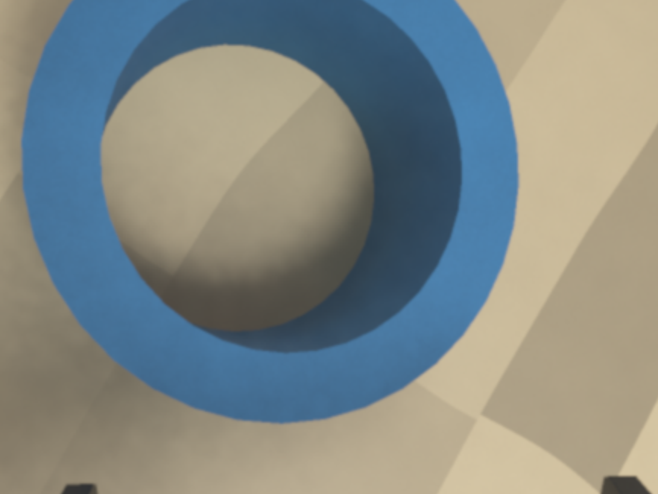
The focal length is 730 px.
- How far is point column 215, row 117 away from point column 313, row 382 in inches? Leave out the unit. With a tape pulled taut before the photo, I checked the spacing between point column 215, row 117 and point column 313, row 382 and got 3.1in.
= 3.1
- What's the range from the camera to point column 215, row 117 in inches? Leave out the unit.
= 7.4
